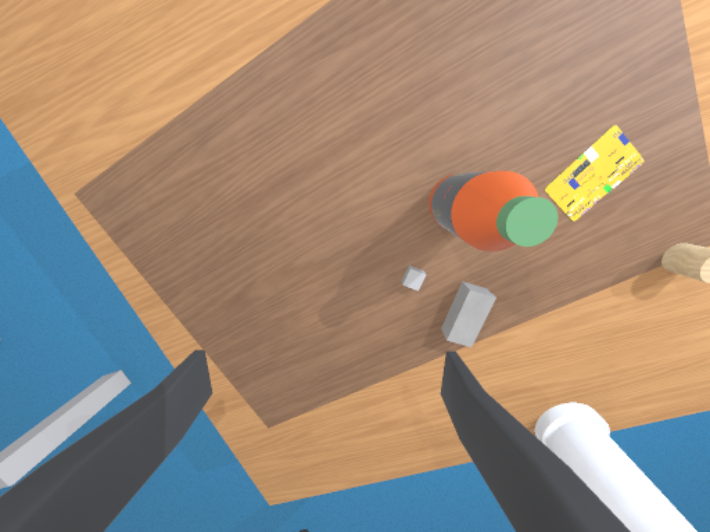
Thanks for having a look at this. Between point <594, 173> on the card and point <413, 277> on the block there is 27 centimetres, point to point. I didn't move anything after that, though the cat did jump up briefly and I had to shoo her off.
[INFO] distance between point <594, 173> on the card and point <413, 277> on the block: 27 centimetres.
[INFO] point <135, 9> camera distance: 32.5 centimetres.
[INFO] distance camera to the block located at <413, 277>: 39.5 centimetres.
